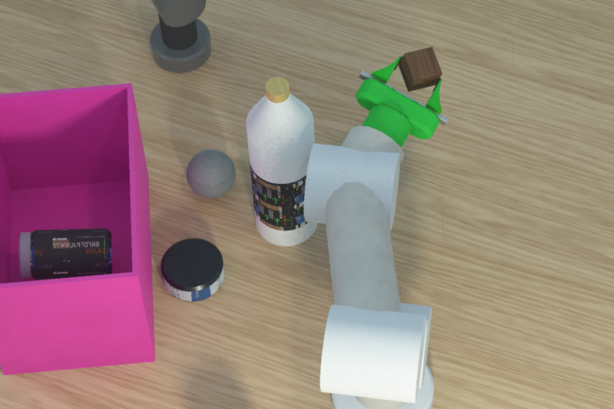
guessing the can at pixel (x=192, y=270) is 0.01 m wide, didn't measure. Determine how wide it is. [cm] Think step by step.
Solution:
Depth ≈ 244.1 cm
Endpoints: (161, 269), (223, 269)
Size in pixels = 223 - 161 = 62 px
Focal length ≈ 1800 px
Real size = depth · size in pixels / focal length = 244.1 · 62 / 1800 = 8.4 cm
